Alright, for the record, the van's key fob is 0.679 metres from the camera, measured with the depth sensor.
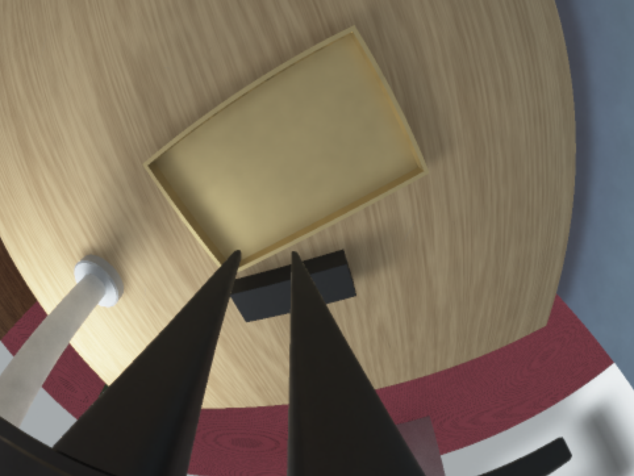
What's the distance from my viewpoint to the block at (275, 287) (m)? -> 0.336 meters
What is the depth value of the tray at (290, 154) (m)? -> 0.294 meters
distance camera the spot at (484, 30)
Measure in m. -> 0.232 meters
